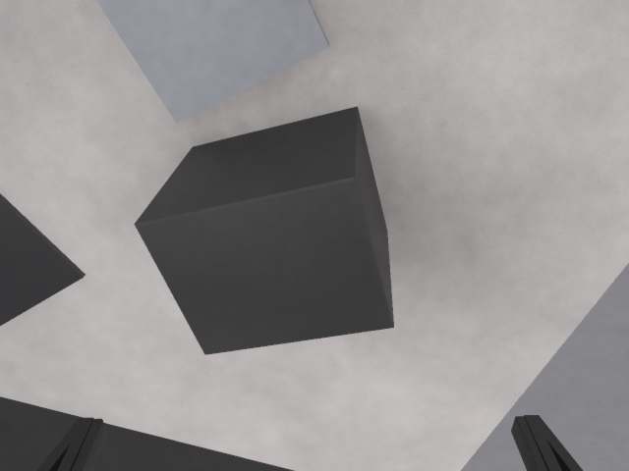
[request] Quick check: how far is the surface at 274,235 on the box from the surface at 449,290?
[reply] 5 inches
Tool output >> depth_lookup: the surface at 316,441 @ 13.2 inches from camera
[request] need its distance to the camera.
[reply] 13.2 inches
